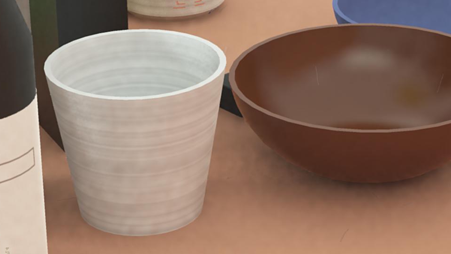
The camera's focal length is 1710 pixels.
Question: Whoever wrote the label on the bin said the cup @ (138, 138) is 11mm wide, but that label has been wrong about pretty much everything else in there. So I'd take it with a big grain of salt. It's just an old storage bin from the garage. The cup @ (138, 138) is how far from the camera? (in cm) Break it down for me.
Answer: True size ≈ 7.6 cm
Opposite edges: (56, 118), (212, 143)
Size in pixels = sqrt((212 - 56)^2 + (143 - 118)^2) = 158 px
Distance from the camera = focal length * true size / size in pixels = 1710 * 7.6 / 158 = 82.3 cm
